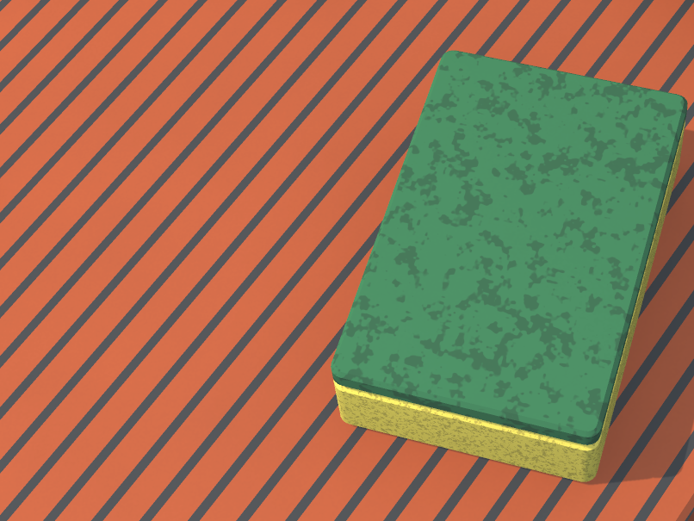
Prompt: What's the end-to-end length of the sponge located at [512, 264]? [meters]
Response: 0.1m

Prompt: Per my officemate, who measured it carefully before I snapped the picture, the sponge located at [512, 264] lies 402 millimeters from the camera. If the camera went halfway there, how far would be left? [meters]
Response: 0.201m

